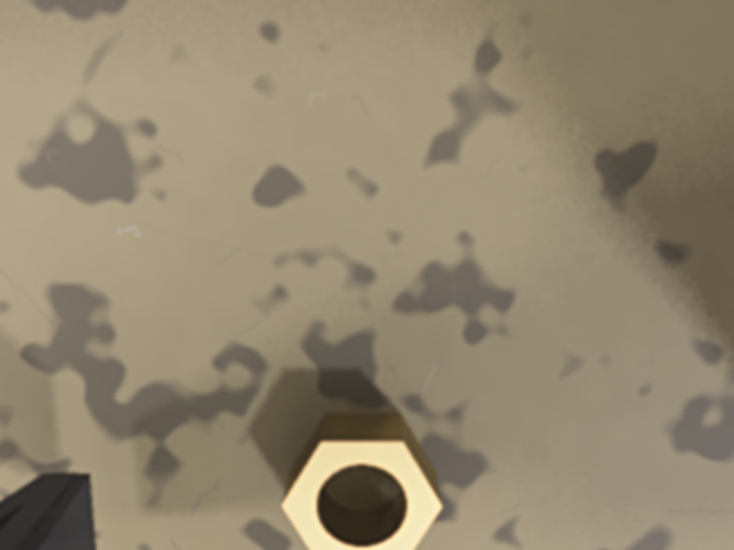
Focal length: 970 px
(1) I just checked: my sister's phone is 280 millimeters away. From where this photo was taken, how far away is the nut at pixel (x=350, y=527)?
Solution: Looks like 120 millimeters.
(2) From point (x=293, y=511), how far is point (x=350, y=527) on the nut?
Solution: About 9 millimeters.
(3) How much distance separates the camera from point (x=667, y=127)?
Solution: Point (x=667, y=127) sits about 110 millimeters away.
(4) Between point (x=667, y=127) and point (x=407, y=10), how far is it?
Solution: Looks like 33 millimeters.
